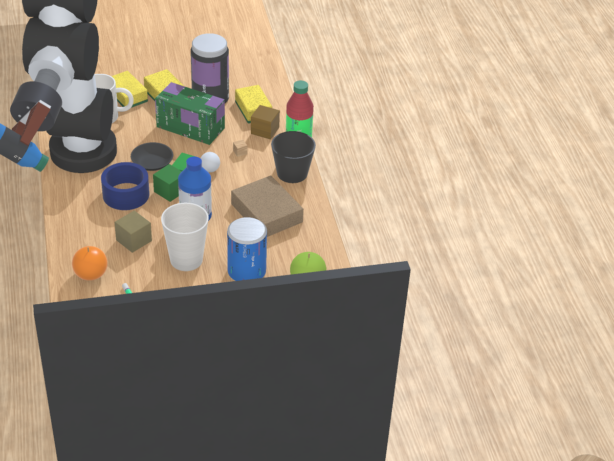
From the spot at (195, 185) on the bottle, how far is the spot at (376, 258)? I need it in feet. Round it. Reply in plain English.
approx 4 feet
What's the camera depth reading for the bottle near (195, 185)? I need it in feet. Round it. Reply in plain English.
I'd say 8 feet.
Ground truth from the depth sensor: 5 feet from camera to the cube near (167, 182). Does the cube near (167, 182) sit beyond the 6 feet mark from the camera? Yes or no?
no
